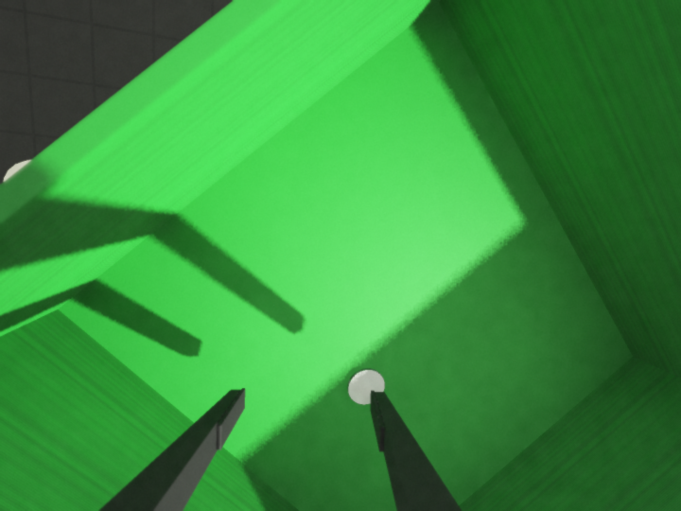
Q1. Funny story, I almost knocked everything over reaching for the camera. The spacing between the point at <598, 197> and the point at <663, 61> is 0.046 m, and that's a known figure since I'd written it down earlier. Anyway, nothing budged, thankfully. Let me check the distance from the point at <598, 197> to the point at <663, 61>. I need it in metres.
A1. 0.046 m.

